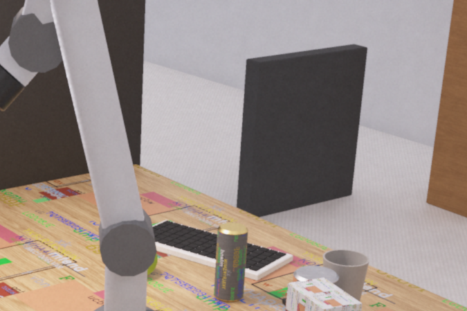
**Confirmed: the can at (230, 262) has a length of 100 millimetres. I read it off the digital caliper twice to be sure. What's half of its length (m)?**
0.05

